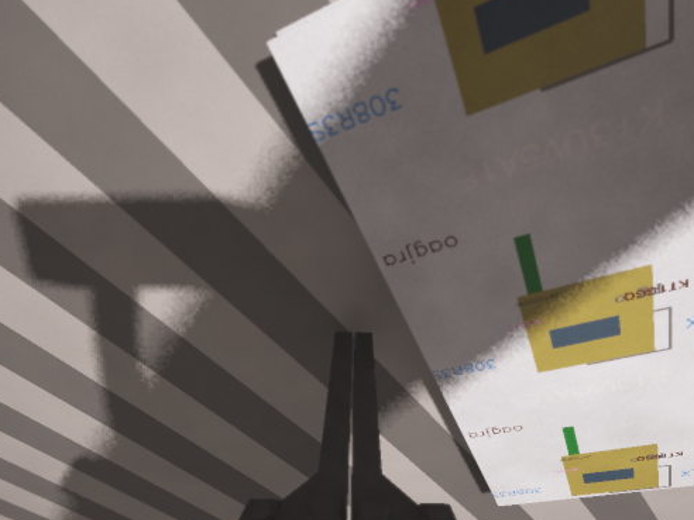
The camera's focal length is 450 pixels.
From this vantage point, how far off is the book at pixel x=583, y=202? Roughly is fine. 11 cm.
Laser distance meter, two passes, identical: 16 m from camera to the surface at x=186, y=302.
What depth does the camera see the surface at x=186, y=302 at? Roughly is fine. That 16 m doesn't fit this picture. I'd estimate 16 cm.
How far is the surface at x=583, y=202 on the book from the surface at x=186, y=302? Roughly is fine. 13 cm.
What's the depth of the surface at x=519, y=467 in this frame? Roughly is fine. 19 cm.
